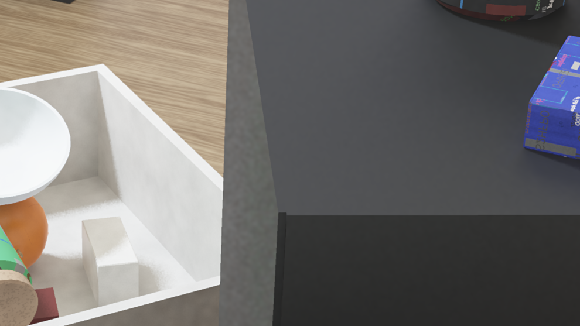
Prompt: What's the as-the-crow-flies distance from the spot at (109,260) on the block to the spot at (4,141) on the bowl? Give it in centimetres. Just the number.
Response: 15.5

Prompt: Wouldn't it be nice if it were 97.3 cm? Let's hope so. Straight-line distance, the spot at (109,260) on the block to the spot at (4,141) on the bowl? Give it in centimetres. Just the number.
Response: 15.5

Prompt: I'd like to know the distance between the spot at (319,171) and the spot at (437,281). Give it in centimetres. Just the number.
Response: 7.2

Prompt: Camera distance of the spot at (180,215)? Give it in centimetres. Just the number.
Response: 144.2

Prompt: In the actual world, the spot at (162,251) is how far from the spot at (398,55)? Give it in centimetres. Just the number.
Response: 69

